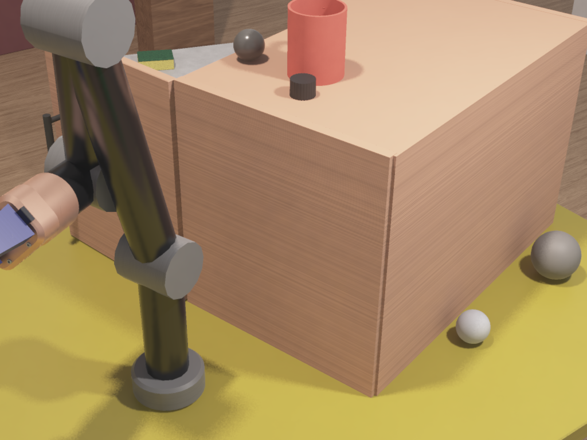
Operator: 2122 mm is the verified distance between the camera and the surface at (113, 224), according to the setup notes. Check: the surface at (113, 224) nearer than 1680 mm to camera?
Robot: No.
